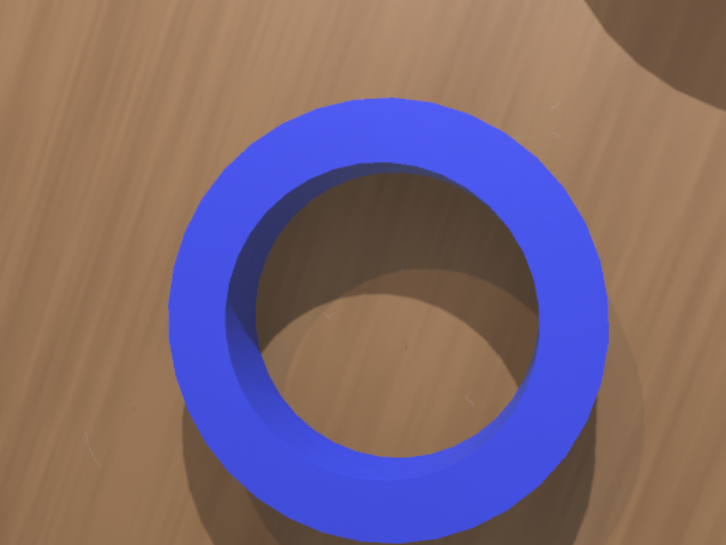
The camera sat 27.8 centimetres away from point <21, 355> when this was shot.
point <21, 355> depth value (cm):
27.8
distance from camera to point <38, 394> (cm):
27.7
